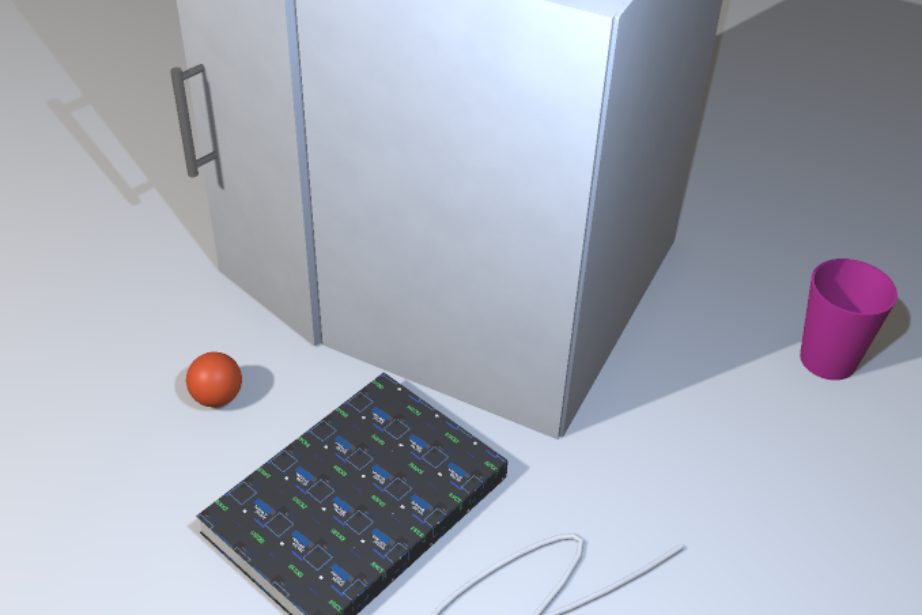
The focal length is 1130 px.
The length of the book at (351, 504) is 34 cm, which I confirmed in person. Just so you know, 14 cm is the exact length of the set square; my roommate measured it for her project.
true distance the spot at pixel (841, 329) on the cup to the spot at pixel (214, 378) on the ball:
87.4 cm
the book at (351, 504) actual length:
34 cm
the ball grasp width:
7.4 cm
